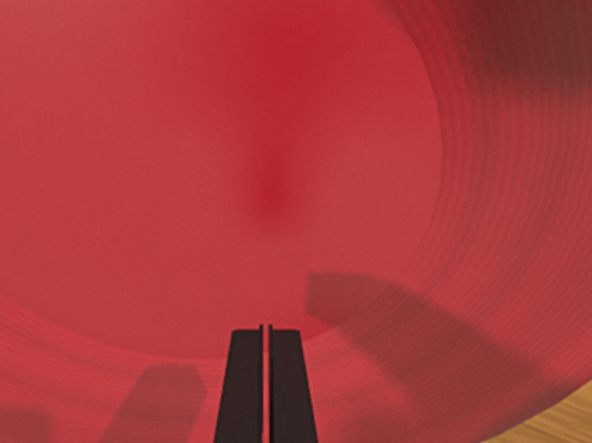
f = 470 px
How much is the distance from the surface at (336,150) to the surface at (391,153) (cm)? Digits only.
1.1
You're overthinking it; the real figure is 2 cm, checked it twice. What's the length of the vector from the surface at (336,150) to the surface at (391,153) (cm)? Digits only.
2
